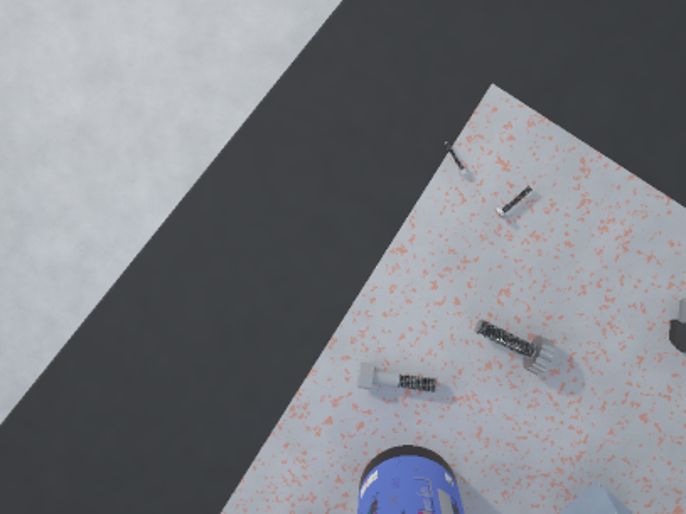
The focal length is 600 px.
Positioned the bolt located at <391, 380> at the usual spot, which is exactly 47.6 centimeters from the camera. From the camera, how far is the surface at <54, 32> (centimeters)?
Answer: The camera is separated from the surface at <54, 32> by 132.2 centimetres.
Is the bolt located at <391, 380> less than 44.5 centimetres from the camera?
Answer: no
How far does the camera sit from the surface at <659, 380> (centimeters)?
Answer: The camera sees the surface at <659, 380> at a depth of 47.9 centimetres.
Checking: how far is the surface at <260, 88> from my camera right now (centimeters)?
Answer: Relative to the camera, the surface at <260, 88> sits at a depth of 131.5 centimetres.
